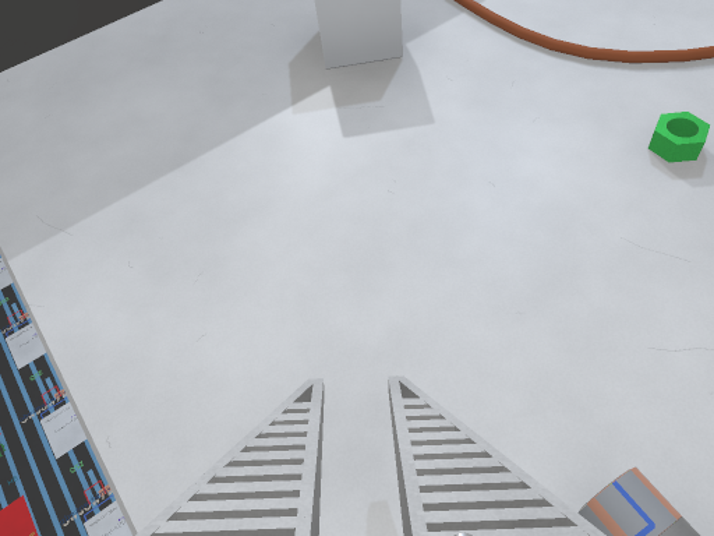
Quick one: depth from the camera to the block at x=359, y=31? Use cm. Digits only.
29.1
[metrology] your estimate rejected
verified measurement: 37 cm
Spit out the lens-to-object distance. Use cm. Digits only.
37
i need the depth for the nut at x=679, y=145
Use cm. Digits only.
29.9
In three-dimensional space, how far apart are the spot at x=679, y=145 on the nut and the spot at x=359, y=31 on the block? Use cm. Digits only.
19.9
